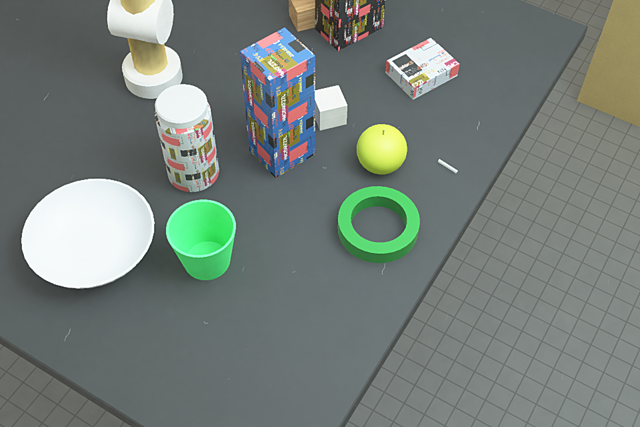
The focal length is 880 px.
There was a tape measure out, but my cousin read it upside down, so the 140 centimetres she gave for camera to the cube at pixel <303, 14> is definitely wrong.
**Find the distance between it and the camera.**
About 139.4 centimetres.

